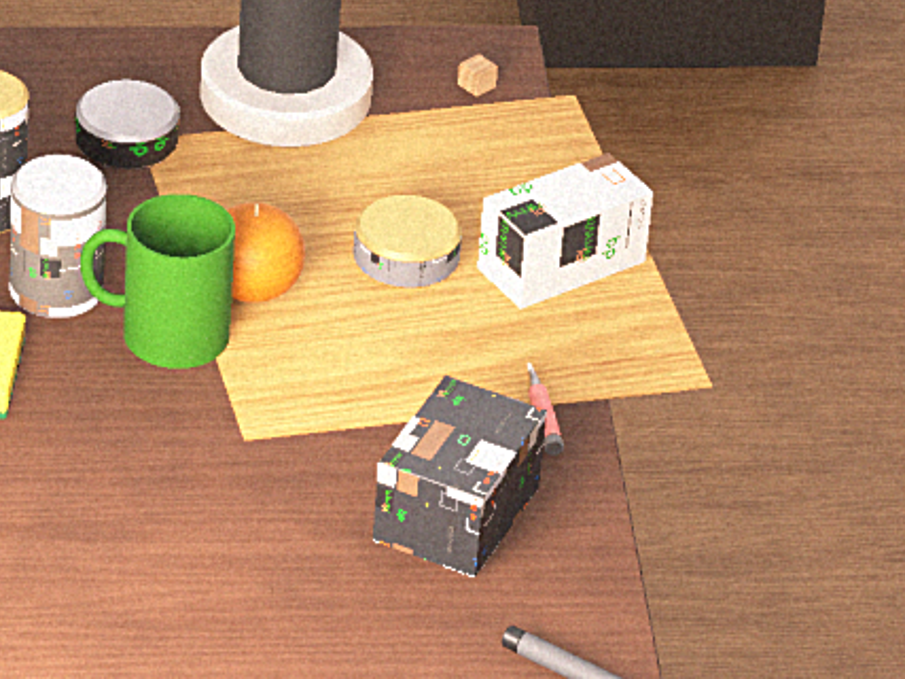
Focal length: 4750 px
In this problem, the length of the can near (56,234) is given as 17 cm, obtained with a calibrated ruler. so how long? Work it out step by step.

Real size: about 17.0 cm (from the question)
So the length is 17.0 cm.
